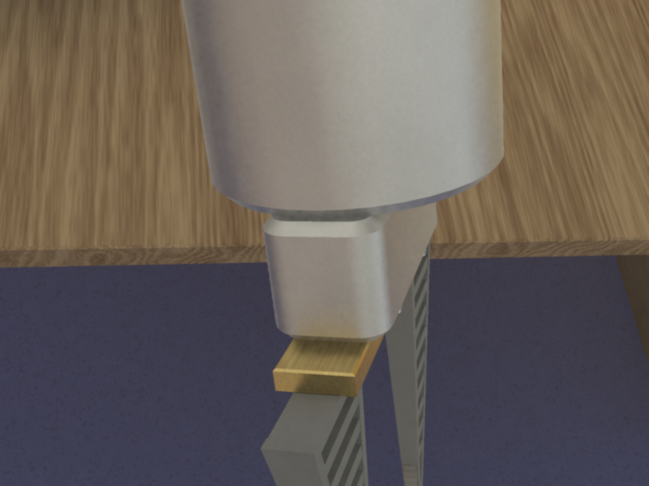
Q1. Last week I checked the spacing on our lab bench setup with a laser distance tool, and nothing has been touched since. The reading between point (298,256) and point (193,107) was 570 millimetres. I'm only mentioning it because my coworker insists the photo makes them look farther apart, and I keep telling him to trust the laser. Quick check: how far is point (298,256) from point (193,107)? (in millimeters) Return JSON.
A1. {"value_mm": 570}

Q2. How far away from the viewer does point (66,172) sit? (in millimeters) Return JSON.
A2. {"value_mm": 703}

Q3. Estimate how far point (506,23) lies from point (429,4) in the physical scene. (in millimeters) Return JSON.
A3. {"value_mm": 724}

